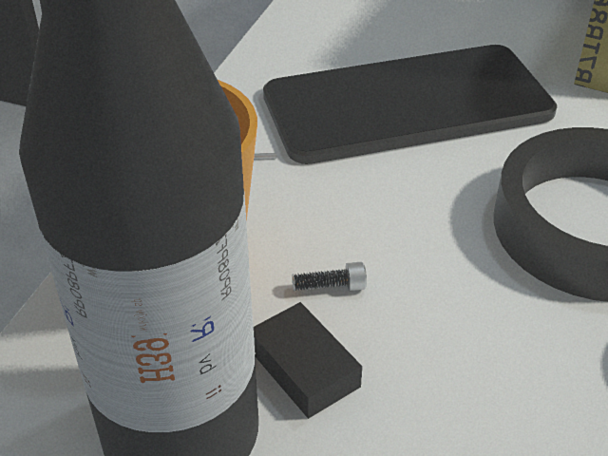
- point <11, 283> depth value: 154.6 centimetres
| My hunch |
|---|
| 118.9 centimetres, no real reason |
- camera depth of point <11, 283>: 154.6 centimetres
